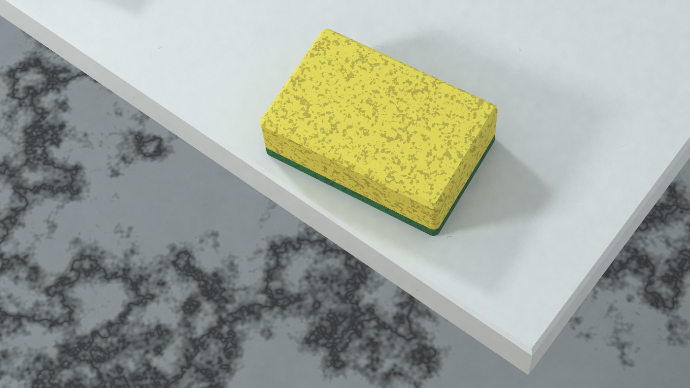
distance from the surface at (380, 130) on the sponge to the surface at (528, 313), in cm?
11

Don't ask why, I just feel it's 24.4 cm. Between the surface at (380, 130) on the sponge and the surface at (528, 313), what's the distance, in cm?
11

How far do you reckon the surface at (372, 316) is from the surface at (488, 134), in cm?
82.5

